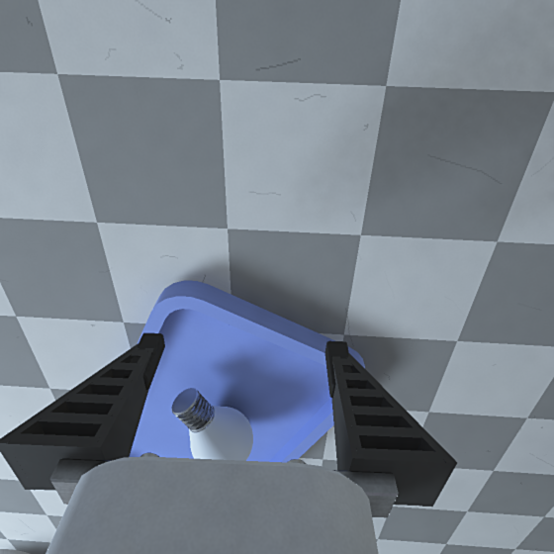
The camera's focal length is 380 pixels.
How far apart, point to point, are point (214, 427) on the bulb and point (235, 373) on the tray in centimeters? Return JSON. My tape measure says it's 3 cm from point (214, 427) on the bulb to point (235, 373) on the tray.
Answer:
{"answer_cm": 3}
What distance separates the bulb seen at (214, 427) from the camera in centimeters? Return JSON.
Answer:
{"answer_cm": 19.9}
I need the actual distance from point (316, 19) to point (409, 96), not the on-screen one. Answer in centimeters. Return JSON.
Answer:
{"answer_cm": 4}
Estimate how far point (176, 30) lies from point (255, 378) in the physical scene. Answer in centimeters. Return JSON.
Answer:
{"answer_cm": 16.5}
